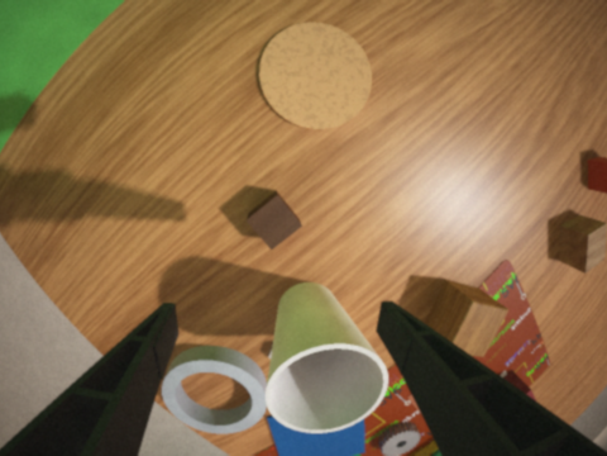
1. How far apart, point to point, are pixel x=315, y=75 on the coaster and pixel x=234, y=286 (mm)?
Looks like 187 mm.
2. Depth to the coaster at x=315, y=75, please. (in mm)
Estimated at 229 mm.
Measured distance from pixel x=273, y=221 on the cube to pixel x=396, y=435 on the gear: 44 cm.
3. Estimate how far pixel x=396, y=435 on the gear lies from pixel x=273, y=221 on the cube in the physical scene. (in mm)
It's 440 mm, as stated.
